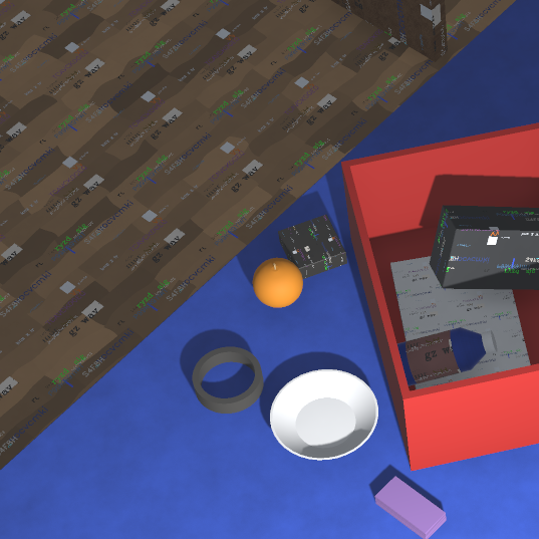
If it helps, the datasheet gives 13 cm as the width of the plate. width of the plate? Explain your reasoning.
Physical size ≈ 13.0 cm (from the question)
Answer: 13.0 cm
